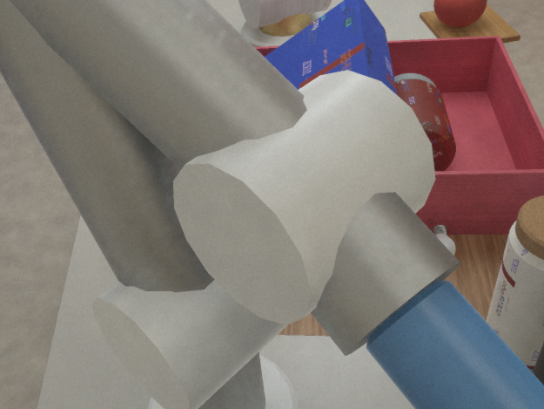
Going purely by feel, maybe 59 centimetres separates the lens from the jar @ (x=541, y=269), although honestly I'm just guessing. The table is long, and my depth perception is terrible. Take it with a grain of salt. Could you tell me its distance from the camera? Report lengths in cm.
~42 centimetres
